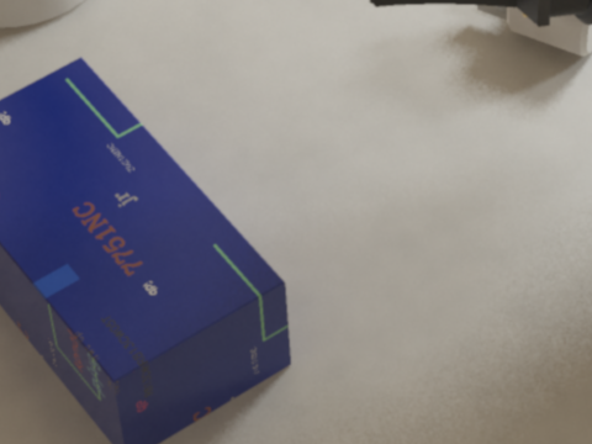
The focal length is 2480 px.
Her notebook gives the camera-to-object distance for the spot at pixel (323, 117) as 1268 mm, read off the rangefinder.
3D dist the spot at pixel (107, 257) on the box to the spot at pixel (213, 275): 50 mm.
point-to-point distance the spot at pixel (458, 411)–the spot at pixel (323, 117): 193 mm.
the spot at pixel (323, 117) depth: 1268 mm.
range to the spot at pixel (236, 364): 1142 mm.
